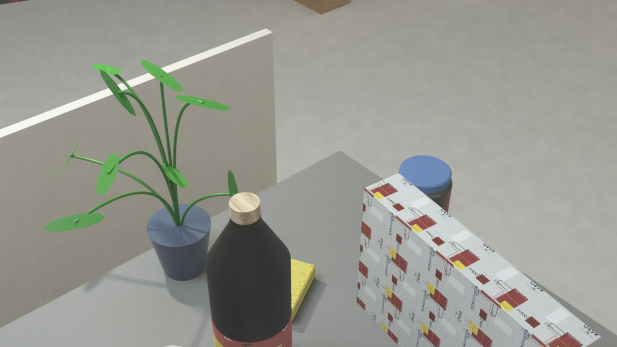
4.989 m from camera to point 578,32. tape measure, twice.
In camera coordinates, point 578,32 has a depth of 4.989 m.
